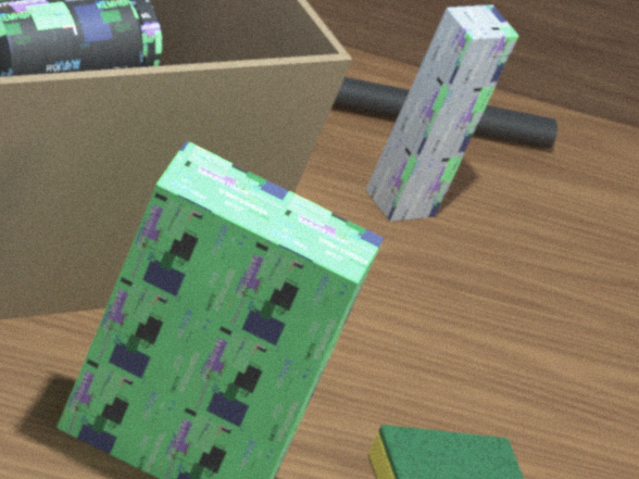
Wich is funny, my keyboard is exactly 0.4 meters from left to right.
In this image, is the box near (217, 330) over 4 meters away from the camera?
no
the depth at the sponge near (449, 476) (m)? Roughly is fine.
3
